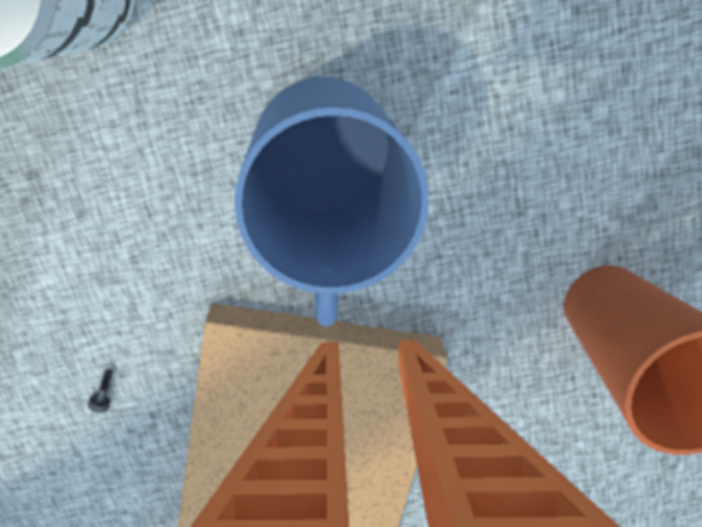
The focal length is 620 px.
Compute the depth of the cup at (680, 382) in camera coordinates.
369 millimetres.

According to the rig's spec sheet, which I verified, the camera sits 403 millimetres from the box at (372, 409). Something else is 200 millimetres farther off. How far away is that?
603 millimetres.

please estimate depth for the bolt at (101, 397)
404 millimetres.

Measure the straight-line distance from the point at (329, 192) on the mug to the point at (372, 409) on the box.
142 millimetres.

